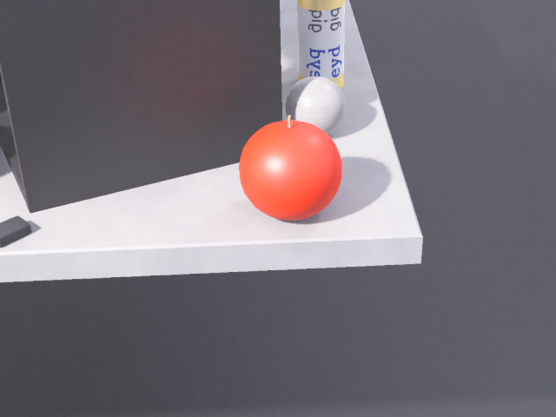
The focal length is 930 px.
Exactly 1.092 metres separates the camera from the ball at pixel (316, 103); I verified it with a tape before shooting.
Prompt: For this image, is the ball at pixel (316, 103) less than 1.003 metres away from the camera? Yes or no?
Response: No.

